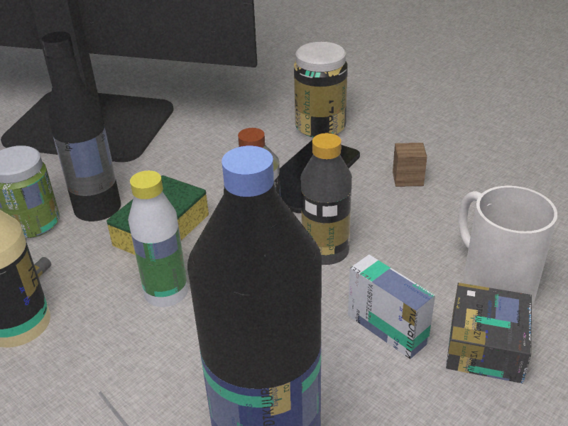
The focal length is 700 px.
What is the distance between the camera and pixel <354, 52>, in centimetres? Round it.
around 123 centimetres
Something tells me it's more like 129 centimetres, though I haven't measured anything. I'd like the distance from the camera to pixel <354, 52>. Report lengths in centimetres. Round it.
around 123 centimetres
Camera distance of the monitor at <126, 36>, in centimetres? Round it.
around 94 centimetres
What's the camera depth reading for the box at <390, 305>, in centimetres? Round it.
around 67 centimetres
